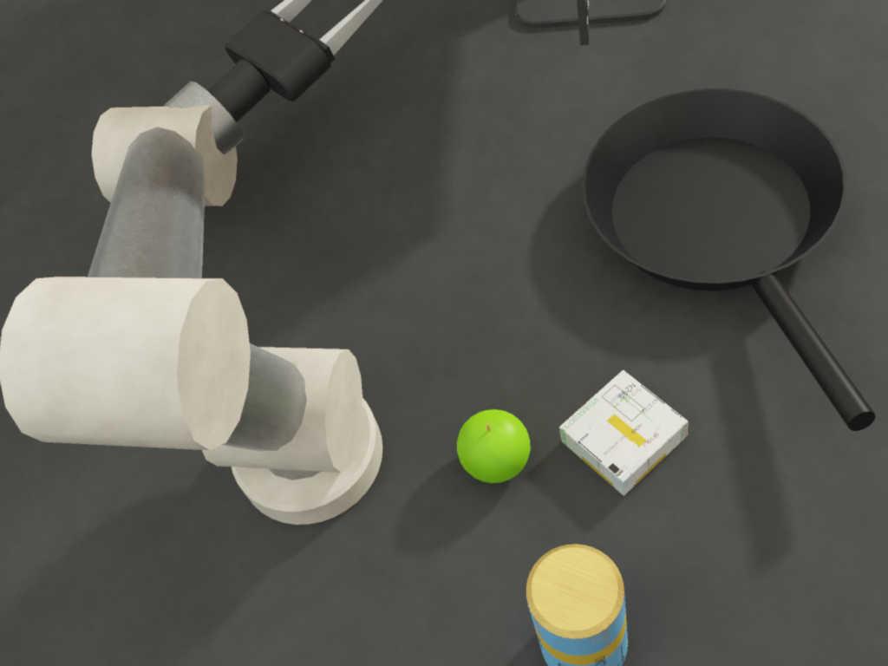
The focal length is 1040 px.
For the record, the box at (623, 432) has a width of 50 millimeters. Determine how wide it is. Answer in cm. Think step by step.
Physical size = 5.0 cm (your figure)
Answer: 5.0 cm
